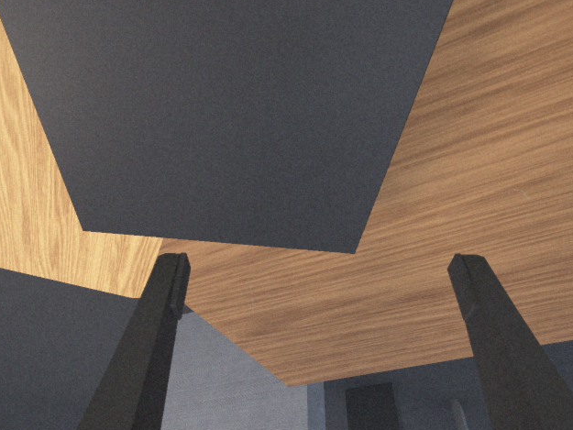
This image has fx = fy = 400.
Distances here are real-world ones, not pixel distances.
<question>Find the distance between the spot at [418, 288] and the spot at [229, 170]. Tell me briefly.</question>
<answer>roughly 24.9 cm</answer>
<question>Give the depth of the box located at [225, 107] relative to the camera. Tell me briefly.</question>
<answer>I'd estimate 20.4 cm.</answer>
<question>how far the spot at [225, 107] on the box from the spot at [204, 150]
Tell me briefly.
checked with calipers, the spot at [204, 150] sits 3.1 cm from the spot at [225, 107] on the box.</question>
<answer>Using the given value, 3.1 cm.</answer>
